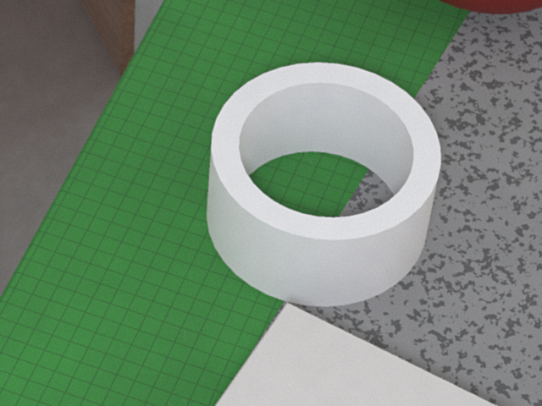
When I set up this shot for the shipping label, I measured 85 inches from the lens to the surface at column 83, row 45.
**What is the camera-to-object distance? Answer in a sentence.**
The depth is 85 inches.

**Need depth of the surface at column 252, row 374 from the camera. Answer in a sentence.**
It's 34 inches away.

